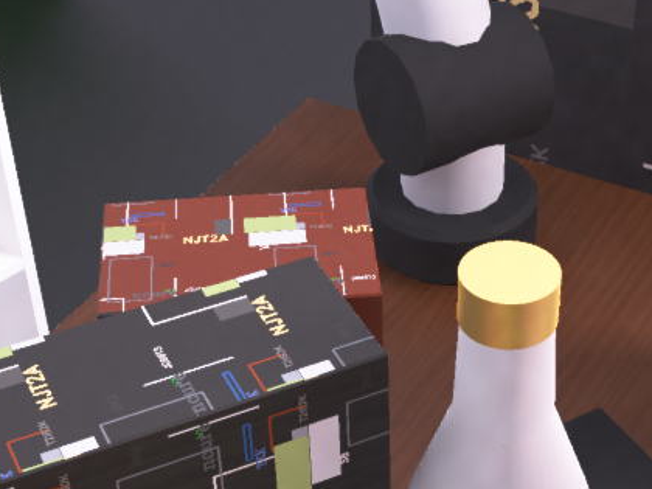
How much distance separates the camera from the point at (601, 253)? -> 0.829 meters
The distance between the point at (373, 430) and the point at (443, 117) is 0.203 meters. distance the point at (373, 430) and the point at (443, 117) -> 0.203 meters
